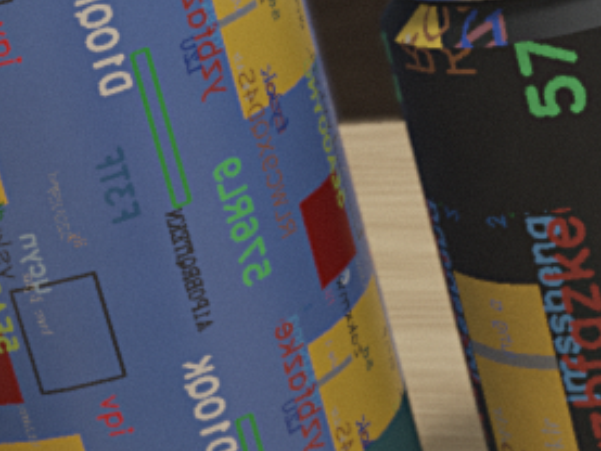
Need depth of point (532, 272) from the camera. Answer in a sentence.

Relative to the camera, point (532, 272) sits at a depth of 40.3 centimeters.

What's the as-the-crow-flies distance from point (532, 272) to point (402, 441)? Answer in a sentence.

Going straight from point (532, 272) to point (402, 441) covers 4.7 centimeters.

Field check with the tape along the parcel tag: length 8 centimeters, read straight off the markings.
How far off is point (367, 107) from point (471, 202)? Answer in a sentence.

A string stretched from point (471, 202) to point (367, 107) would measure 198.6 centimeters.

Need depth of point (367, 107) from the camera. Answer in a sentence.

The range from the camera to point (367, 107) is 238.8 centimeters.

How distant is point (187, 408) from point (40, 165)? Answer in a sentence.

Measured point to point, point (40, 165) and point (187, 408) are 4.6 centimeters apart.

